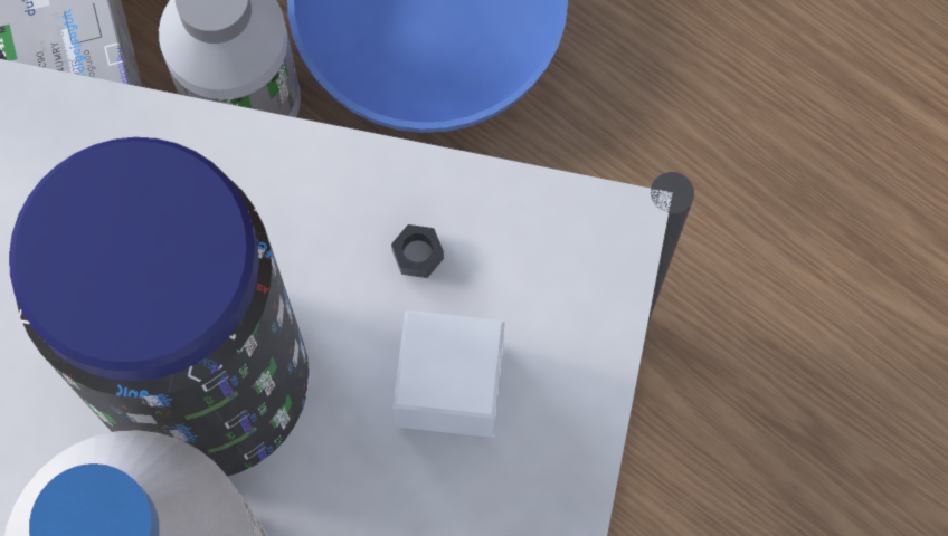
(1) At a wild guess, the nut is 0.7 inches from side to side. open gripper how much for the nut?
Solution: 0.6 inches
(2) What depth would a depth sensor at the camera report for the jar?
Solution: 19.4 inches
